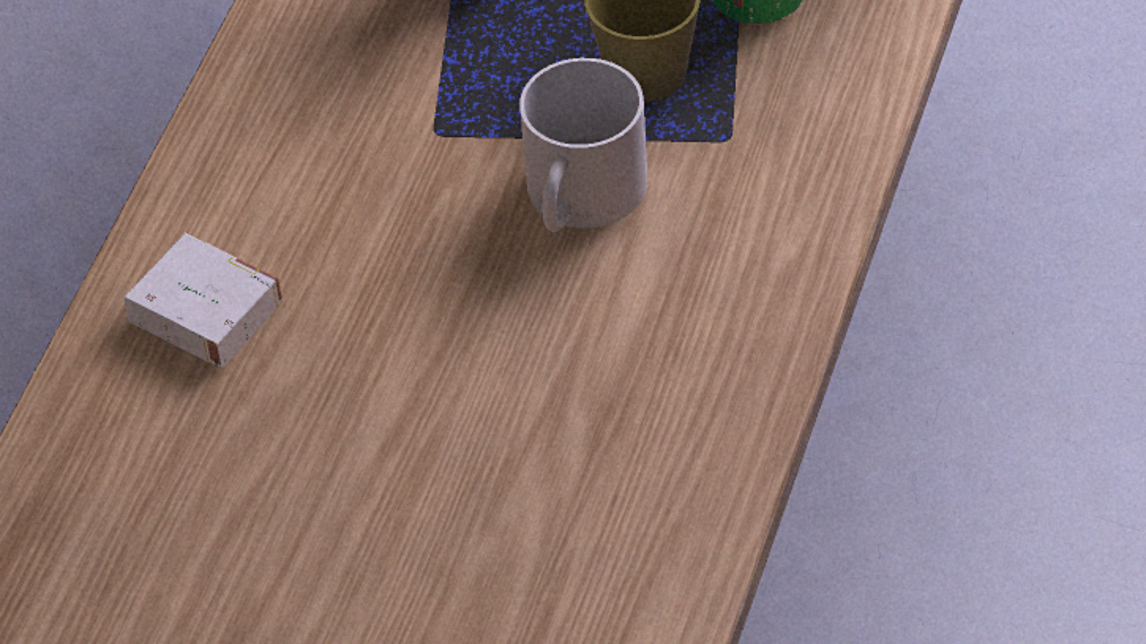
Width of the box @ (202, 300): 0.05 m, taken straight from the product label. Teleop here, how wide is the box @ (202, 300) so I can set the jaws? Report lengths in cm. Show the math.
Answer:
Real span = 5.0 cm (from the question)
So the width is 5.0 cm.
